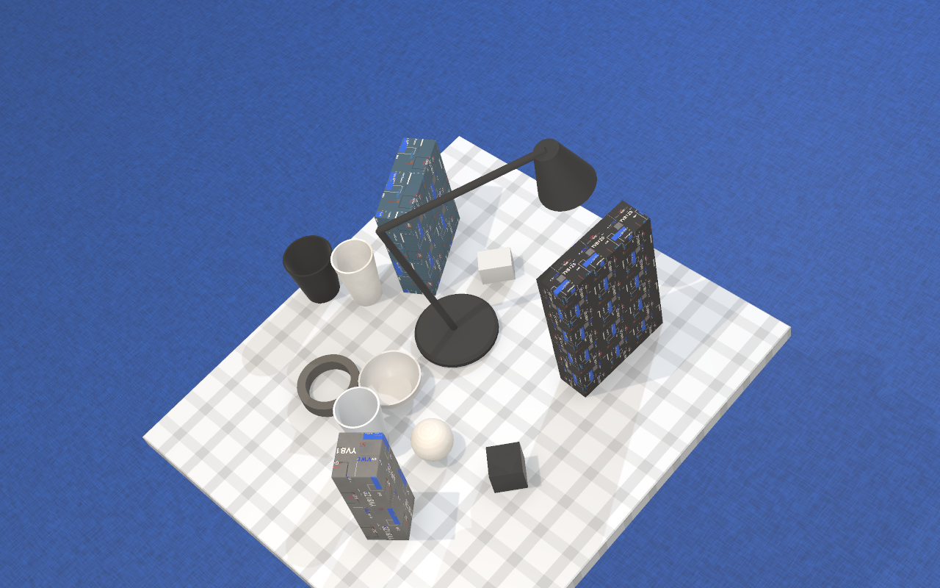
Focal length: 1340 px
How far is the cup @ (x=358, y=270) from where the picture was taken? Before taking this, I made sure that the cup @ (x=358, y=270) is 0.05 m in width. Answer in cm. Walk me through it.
Real size = 5.0 cm (as stated)
Endpoints: (343, 282), (375, 262)
Apparent size = √((375 - 343)² + (282 - 262)²) = 38 px
Depth = focal length × real size / apparent size = 1340 × 5.0 / 38 = 176.3 cm
